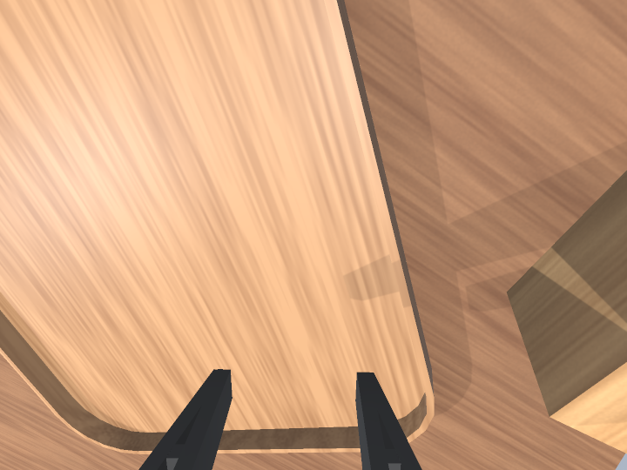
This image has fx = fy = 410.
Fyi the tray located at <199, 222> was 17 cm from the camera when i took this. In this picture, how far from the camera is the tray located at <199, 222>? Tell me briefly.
Using the given value, 17 cm.

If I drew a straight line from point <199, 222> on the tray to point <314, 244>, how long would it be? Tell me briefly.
I get 4.8 cm.

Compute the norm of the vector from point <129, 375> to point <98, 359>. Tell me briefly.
1.9 cm

